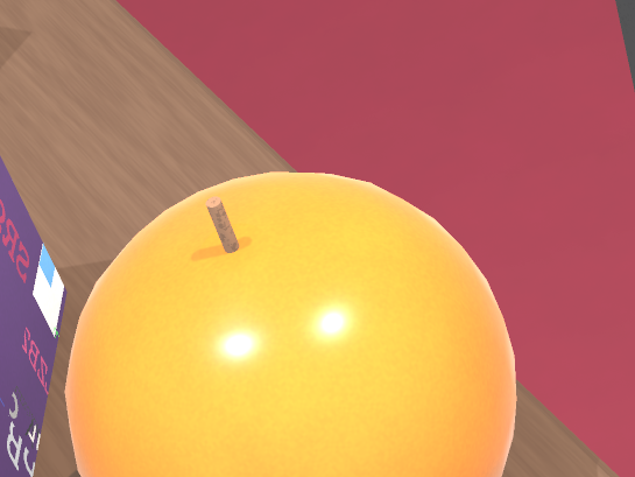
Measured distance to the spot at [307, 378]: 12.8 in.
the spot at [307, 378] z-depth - 12.8 in
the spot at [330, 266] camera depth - 13.1 in
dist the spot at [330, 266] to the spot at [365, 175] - 49 in
